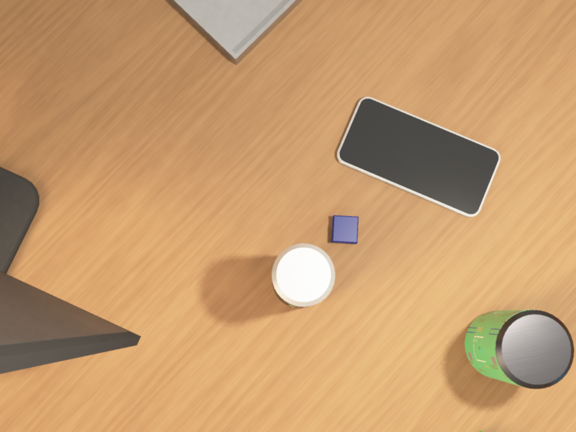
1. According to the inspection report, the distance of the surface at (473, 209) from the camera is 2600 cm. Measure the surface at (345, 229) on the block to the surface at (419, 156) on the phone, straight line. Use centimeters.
Roughly 10.5 cm
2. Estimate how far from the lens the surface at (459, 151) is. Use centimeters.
Roughly 82 cm
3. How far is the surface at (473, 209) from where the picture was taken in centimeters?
2600 cm can't be right. It looks like about 81.3 cm.
